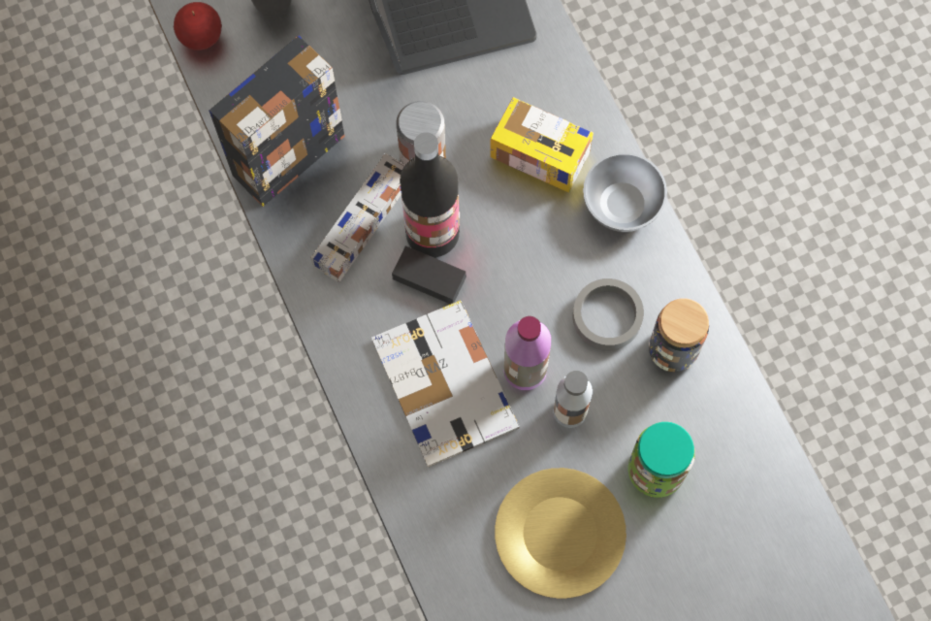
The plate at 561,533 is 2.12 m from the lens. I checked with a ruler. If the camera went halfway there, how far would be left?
1.06 m
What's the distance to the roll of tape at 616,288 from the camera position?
~2.22 m
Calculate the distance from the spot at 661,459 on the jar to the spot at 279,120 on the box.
~0.66 m
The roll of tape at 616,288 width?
~0.1 m
